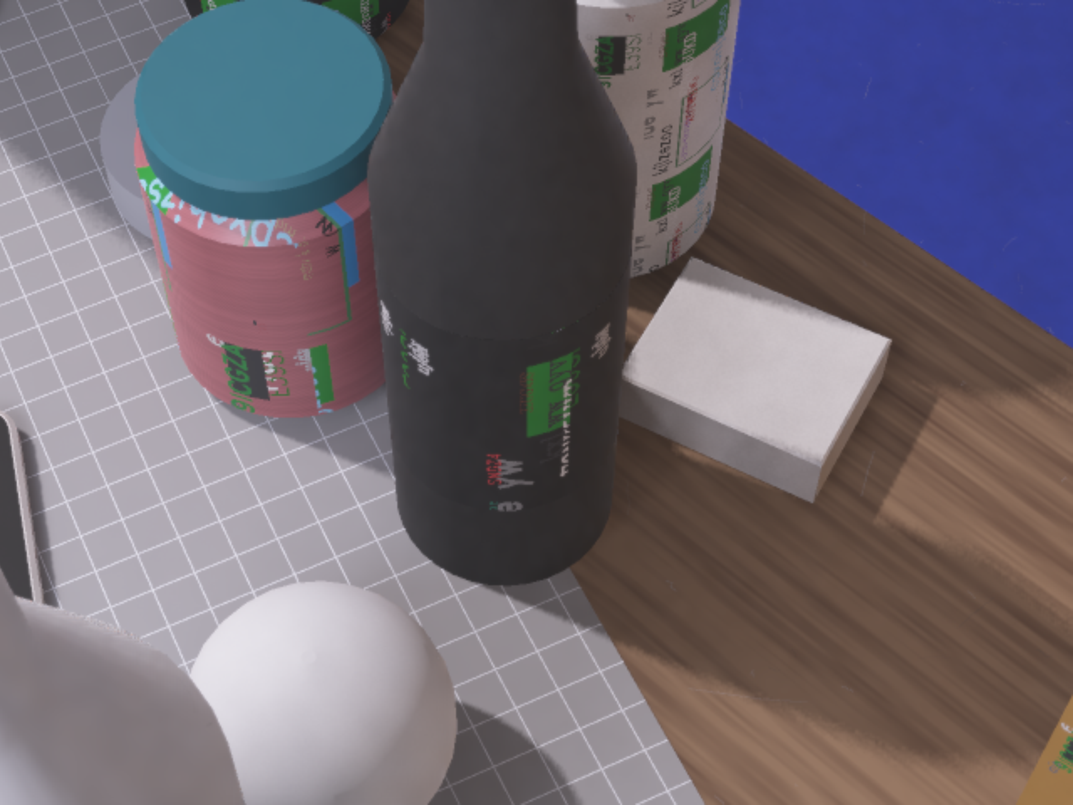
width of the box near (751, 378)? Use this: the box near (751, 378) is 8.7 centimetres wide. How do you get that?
Physical size = 8.7 cm (your figure)
So the width is 8.7 cm.
